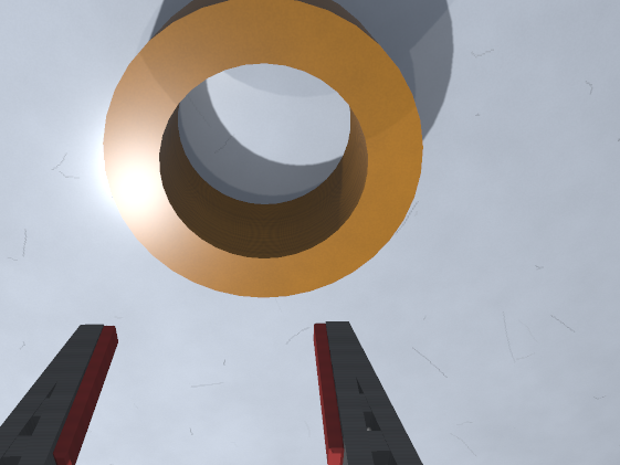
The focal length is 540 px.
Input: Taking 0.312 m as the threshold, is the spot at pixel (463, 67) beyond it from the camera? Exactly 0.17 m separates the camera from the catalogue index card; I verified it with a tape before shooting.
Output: no
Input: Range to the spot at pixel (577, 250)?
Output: 0.282 m
